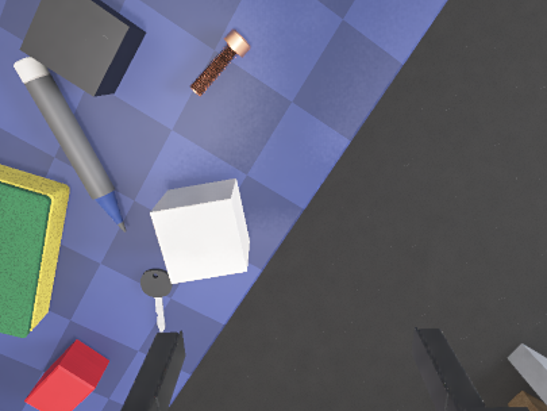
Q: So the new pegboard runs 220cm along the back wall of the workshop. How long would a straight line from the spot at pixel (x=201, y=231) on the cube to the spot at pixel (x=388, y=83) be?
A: 15.8cm
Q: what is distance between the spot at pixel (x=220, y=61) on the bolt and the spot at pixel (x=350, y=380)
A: 136.6cm
